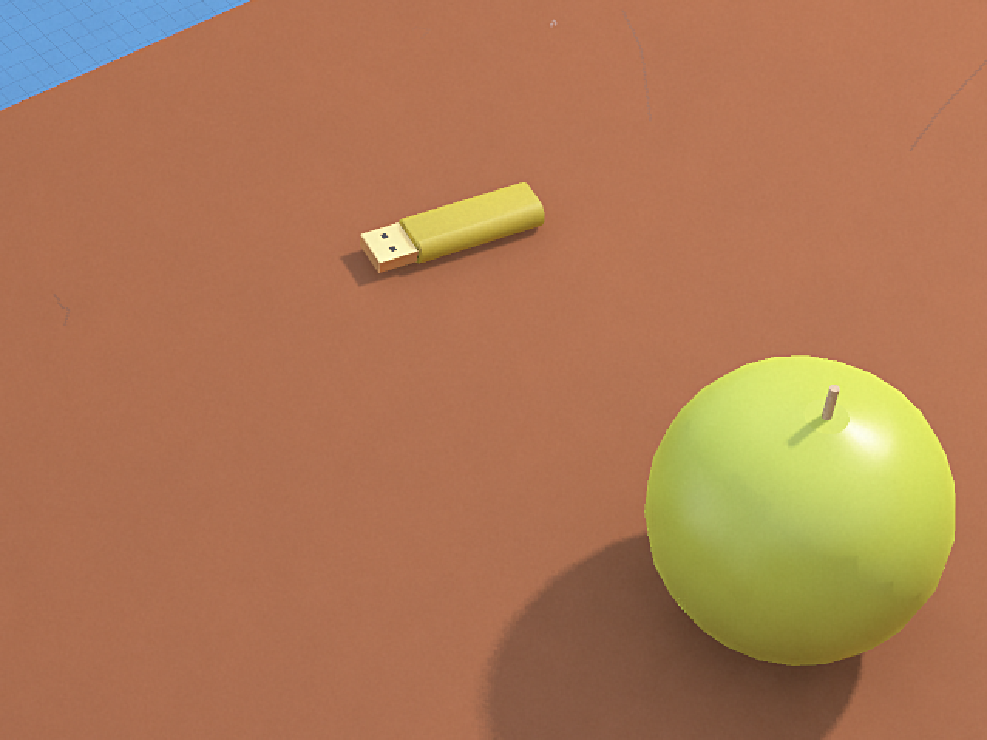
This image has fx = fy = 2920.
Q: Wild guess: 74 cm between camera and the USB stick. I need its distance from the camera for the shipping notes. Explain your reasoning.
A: Physical size ≈ 1.4 cm
Edges: (445, 205), (459, 251)
Size in the image = √((459 − 445)² + (251 − 205)²) = 48 px
Depth = focal length × physical size / size in the image = 2920 × 1.4 / 48 = 85.2 cm
